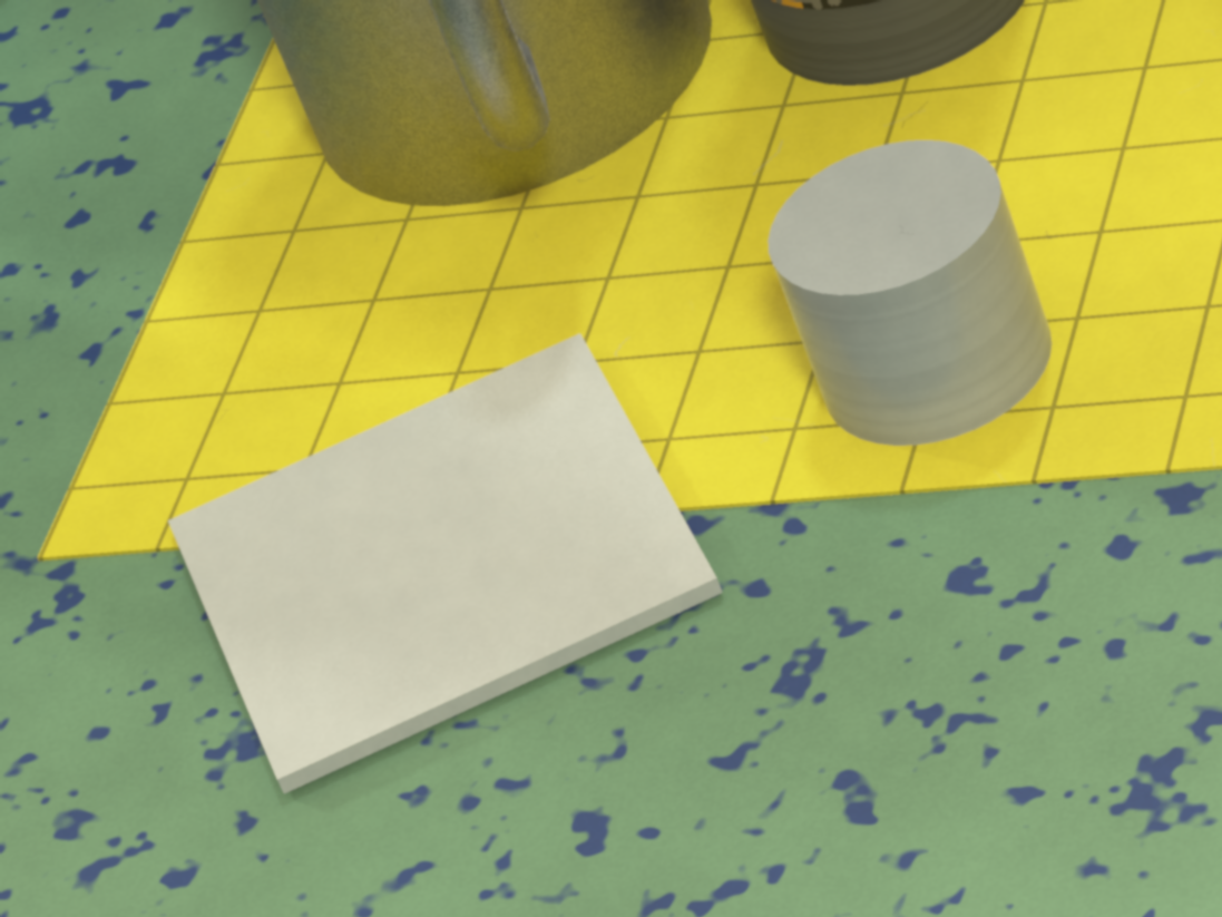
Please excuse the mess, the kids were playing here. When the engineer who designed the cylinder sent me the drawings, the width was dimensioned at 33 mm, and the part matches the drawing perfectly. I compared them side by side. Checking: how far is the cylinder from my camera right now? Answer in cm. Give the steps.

Actual size = 3.3 cm (your figure)
Edges: (800, 334), (1022, 251)
Size in pixels = sqrt((1022 - 800)^2 + (334 - 251)^2) = 237 px
Focal length ≈ 5620 px
Depth = focal length * actual size / size in pixels = 5620 * 3.3 / 237 = 78.3 cm
